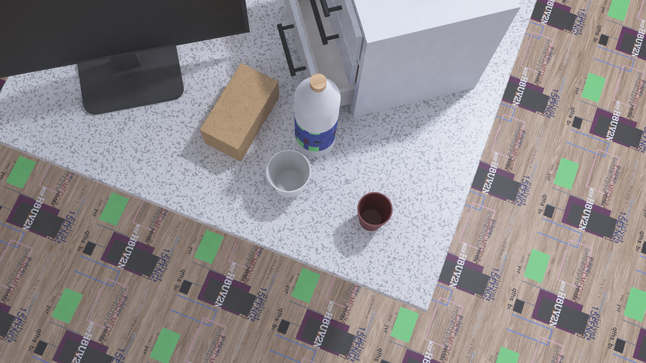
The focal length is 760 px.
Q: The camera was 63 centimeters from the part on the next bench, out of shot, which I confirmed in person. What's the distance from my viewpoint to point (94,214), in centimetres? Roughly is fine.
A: 246 centimeters
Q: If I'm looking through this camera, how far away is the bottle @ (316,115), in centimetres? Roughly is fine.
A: 141 centimeters
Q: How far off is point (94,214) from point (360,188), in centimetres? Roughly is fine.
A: 117 centimeters
